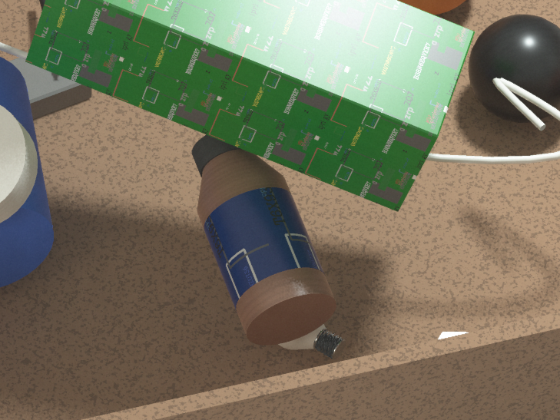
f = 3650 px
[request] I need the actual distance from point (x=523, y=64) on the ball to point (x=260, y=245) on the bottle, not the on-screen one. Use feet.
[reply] 0.7 ft
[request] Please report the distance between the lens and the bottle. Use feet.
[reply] 5.8 ft
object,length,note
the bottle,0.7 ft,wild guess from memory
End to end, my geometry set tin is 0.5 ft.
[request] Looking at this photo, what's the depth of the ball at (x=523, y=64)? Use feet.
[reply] 6.2 ft
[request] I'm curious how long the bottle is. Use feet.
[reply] 0.3 ft
